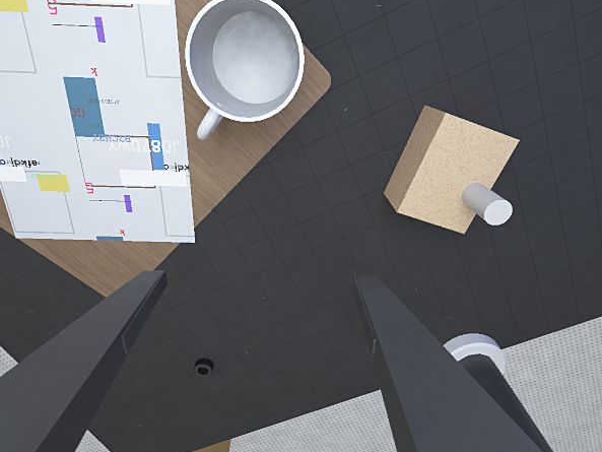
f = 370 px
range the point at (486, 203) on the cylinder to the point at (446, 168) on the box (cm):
5.1
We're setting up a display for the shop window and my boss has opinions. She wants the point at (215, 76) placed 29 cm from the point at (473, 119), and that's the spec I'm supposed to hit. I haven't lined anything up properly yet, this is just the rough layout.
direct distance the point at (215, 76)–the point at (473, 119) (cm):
26.5
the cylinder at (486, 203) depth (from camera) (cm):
32
